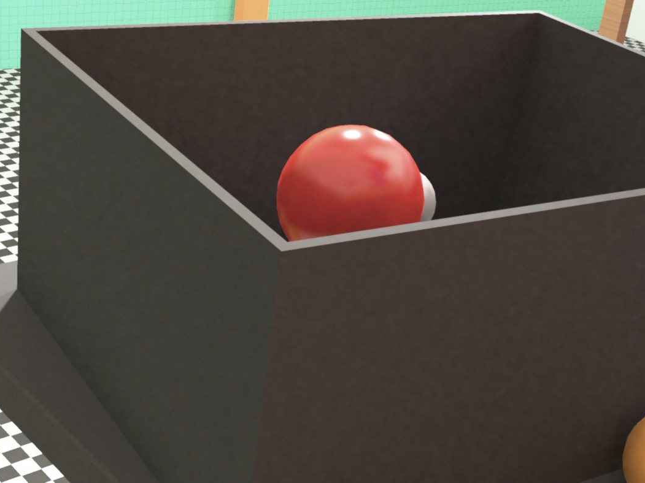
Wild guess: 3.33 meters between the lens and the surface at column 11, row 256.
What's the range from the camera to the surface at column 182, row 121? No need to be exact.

0.74 meters

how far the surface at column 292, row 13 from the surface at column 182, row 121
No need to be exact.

3.51 meters

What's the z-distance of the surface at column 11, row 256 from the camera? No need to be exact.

2.51 meters

